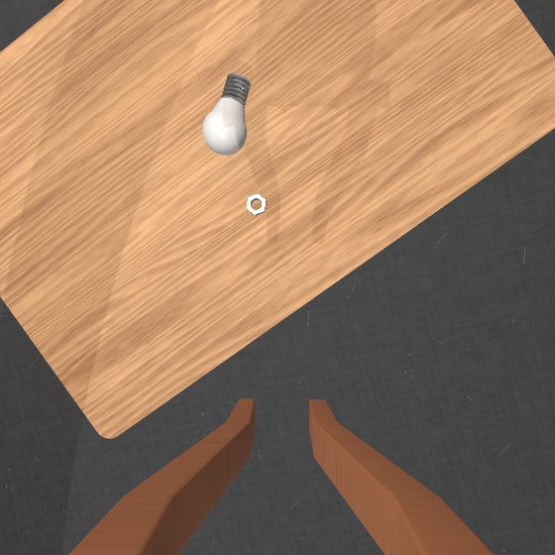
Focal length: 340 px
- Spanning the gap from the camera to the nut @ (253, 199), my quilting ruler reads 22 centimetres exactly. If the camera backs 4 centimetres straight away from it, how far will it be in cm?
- 26 centimetres
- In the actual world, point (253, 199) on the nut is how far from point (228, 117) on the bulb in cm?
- 5 centimetres
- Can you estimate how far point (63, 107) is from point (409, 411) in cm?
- 31.1 centimetres
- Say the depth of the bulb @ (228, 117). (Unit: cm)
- 19.7 centimetres
